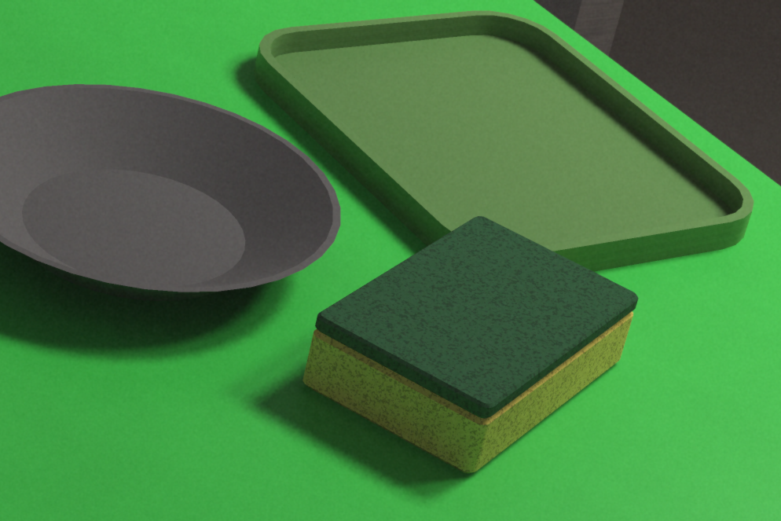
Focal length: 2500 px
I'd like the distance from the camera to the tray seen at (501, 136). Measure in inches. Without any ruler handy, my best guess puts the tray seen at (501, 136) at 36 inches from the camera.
41.6
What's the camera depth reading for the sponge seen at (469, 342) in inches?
33.7
